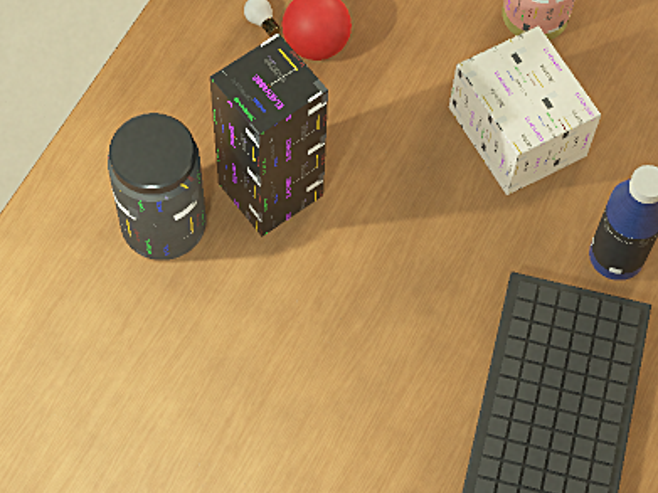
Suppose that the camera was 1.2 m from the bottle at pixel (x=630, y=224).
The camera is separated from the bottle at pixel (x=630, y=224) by 1.2 m.
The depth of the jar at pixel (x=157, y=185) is 1.17 m.
